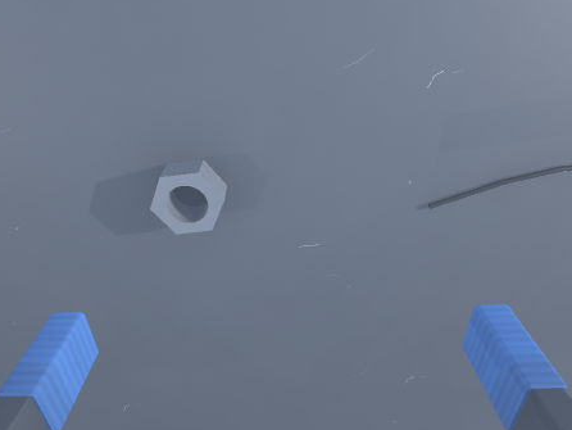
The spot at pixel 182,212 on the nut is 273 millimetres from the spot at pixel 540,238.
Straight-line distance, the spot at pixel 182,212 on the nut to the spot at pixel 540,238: 273 millimetres.
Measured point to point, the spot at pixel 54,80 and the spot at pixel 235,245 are 159 millimetres apart.
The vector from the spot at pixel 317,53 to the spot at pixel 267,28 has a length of 32 millimetres.
